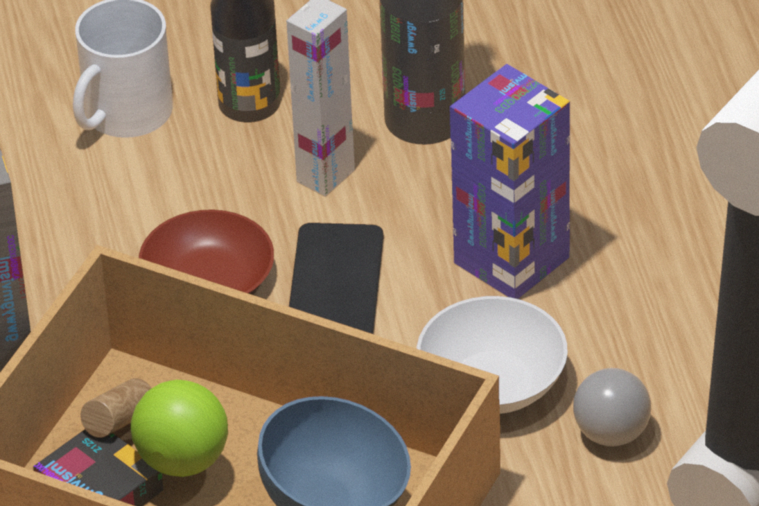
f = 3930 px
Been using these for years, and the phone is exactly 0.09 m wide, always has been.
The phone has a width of 0.09 m.
